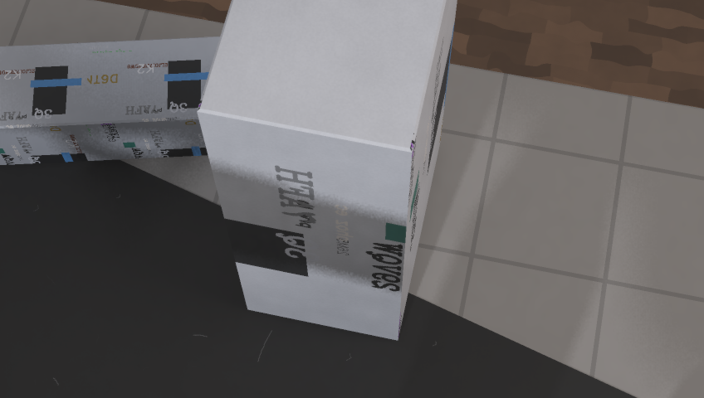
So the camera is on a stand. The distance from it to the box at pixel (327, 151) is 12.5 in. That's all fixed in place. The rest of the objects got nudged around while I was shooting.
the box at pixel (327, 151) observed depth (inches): 12.5
